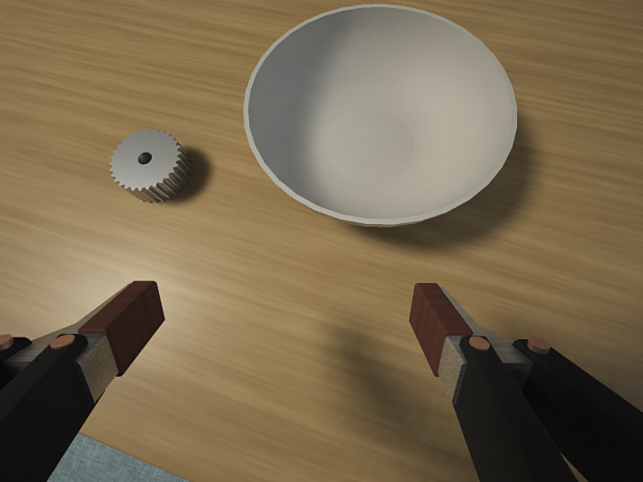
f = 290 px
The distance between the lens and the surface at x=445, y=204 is 16.5 cm.
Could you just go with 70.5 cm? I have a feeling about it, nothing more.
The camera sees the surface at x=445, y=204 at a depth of 16.5 cm.
